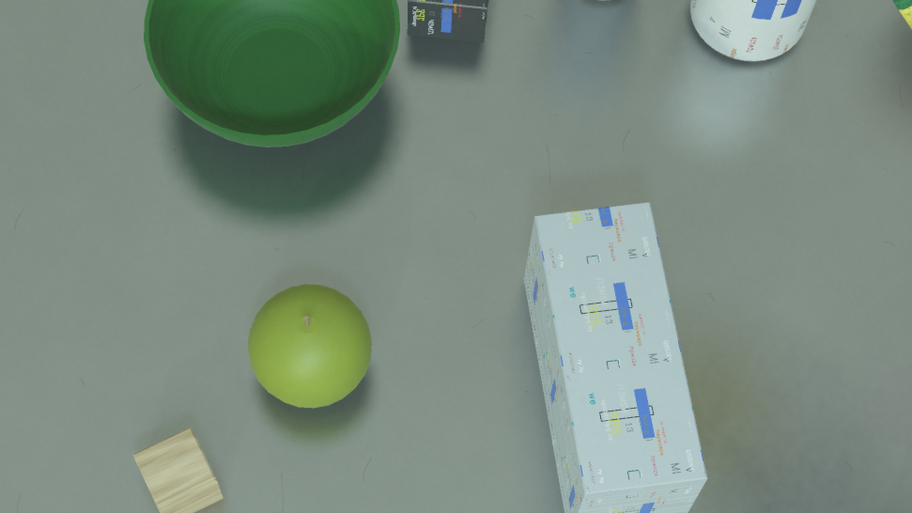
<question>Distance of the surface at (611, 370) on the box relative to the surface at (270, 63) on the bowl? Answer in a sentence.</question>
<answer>That's roughly 31.8 cm.</answer>
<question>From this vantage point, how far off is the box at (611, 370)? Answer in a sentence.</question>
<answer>It's 91.7 cm away.</answer>
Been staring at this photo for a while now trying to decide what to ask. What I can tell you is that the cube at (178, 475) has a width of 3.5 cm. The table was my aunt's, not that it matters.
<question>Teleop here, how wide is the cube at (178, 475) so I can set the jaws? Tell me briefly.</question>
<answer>3.5 cm</answer>
